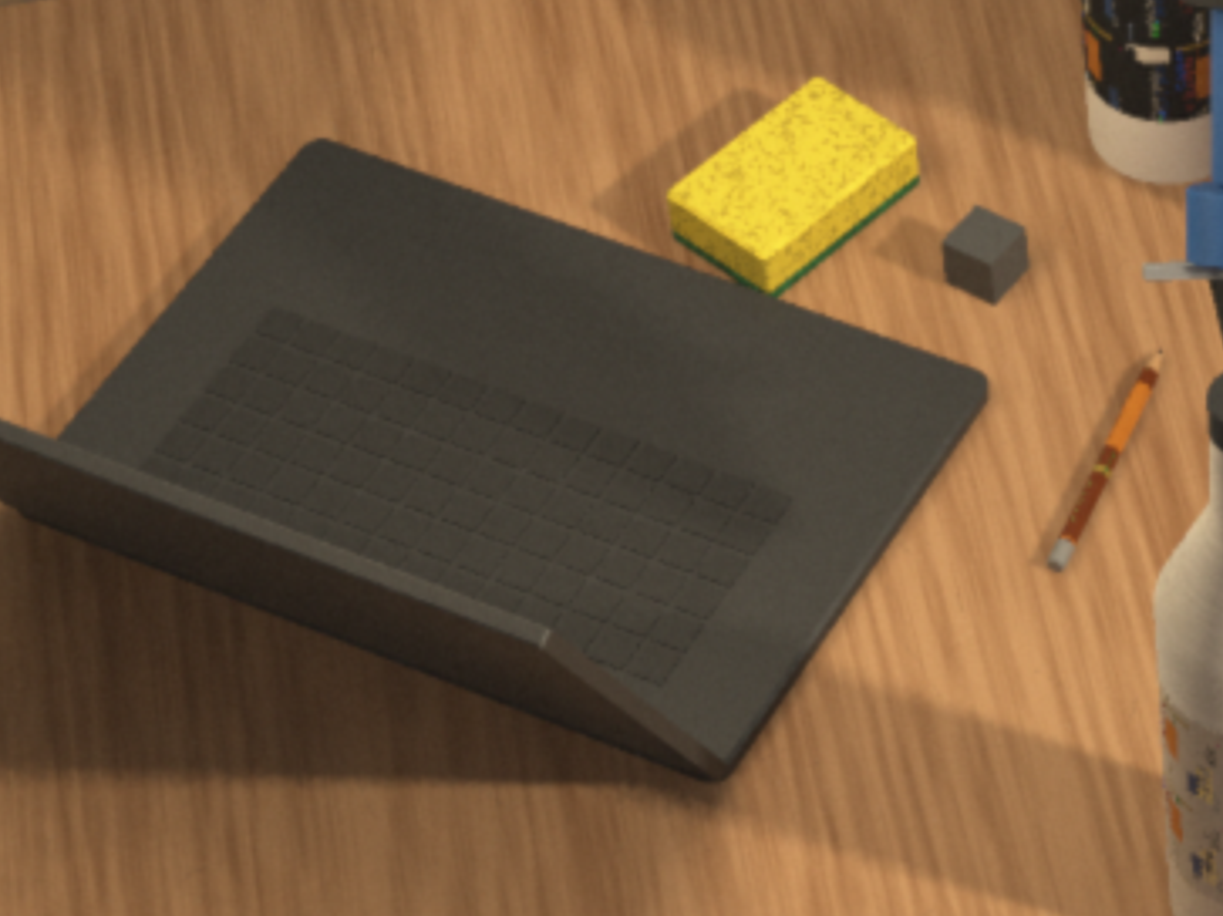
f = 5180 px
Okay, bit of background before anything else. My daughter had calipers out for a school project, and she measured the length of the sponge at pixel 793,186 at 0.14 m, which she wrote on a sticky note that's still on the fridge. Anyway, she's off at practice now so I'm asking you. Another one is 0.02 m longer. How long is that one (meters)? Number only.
0.16
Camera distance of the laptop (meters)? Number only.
3
